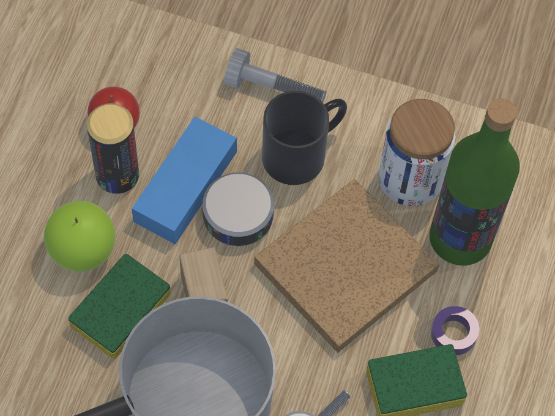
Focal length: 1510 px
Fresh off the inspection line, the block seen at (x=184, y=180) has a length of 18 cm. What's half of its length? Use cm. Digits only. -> 9
